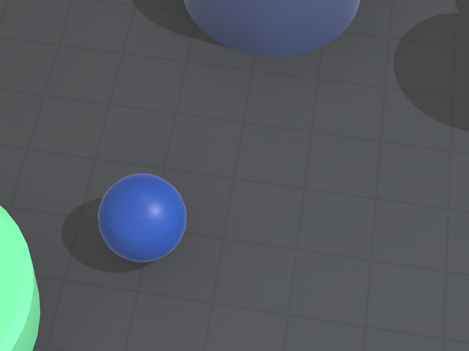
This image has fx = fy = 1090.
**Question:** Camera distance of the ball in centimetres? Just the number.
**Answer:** 46.9

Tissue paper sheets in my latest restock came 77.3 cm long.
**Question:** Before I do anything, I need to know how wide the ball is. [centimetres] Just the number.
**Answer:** 3.9

